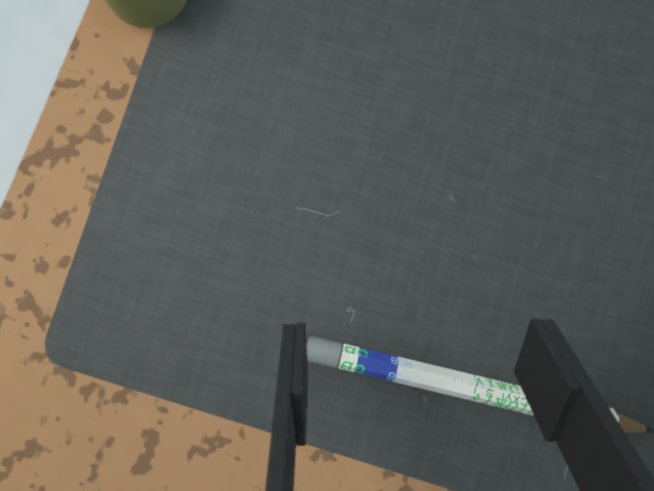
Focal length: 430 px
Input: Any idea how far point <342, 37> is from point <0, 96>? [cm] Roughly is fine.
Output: The direct distance between point <342, 37> and point <0, 96> works out to 126cm.
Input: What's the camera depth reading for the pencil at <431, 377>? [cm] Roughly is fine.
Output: In camera coordinates, the pencil at <431, 377> has a depth of 17cm.
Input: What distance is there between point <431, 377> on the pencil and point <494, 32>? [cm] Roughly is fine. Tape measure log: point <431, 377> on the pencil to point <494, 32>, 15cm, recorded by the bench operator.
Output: From point <431, 377> on the pencil to point <494, 32> it is 15cm.
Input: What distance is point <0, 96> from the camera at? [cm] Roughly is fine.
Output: Point <0, 96> has a depth from the camera of 107cm.
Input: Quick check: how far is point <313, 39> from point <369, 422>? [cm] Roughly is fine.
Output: The straight-line distance between point <313, 39> and point <369, 422> is 16cm.
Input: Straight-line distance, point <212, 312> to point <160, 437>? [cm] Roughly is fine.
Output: Measured in 3D, the distance from point <212, 312> to point <160, 437> is 5cm.
